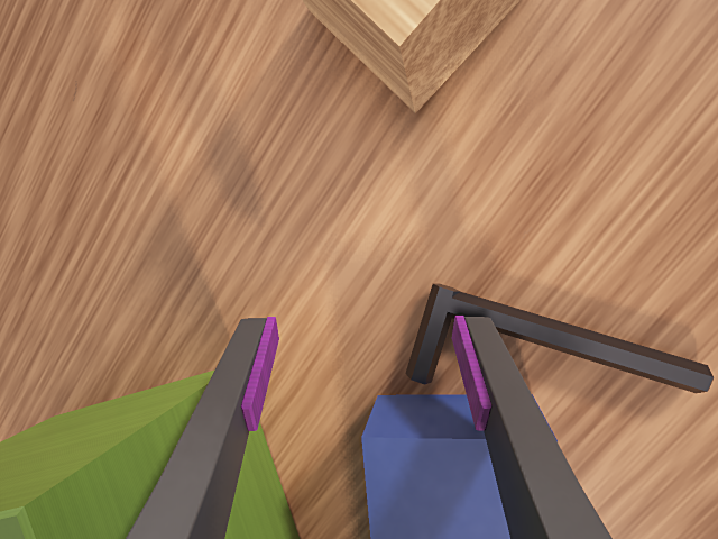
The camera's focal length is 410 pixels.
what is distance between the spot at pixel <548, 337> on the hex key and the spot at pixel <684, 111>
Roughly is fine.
6 centimeters

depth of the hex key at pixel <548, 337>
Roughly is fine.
10 centimeters

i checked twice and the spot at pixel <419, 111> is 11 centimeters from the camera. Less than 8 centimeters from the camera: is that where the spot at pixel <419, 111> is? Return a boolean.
false

